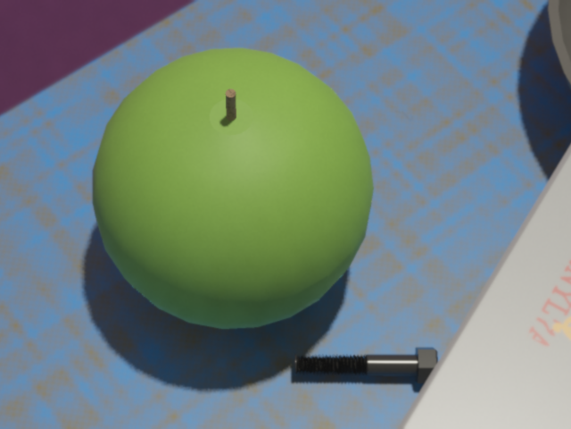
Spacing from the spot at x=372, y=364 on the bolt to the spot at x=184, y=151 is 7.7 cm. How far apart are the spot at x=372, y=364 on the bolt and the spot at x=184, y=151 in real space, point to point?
7.7 cm
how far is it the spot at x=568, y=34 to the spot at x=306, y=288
Approx. 11.5 cm
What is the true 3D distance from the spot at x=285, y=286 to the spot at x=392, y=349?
Approx. 4.9 cm
